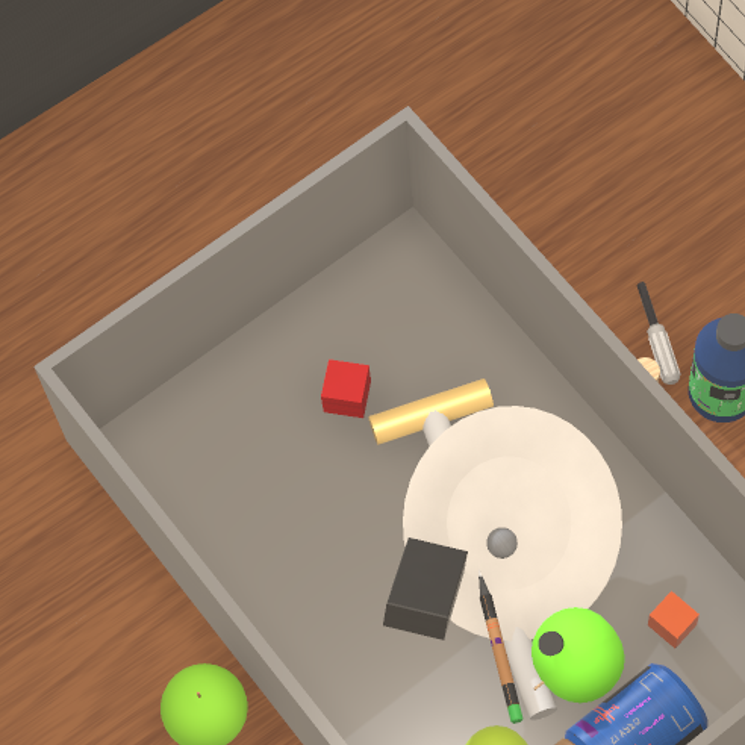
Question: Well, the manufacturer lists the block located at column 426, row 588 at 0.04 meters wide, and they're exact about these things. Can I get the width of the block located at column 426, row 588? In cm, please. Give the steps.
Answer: Real span = 4.0 cm (your figure)
Answer: 4.0 cm
